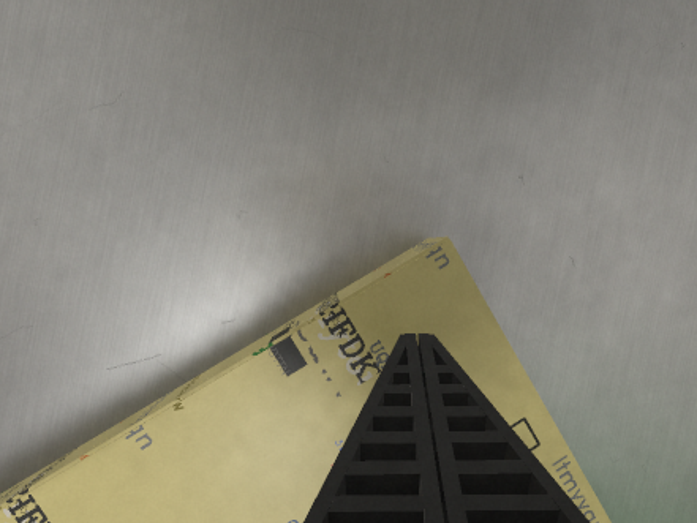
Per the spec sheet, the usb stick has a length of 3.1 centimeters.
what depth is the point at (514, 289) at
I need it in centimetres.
17.3

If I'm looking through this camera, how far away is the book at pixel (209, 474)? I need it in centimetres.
14.1

